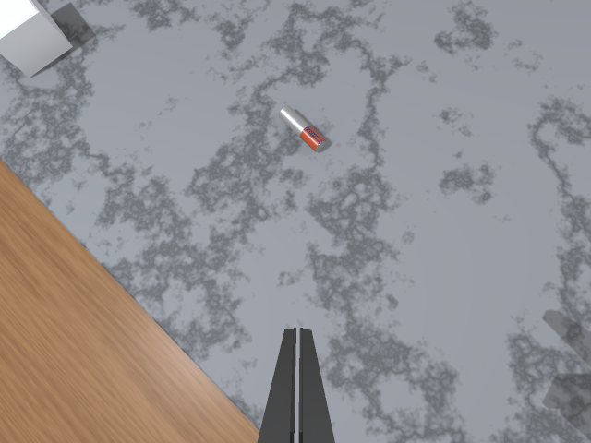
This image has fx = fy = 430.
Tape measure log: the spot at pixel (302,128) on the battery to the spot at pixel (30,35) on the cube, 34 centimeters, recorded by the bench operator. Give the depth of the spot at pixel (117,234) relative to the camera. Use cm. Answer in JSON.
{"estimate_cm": 48}
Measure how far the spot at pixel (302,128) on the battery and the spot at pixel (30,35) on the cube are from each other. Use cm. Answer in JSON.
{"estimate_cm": 34}
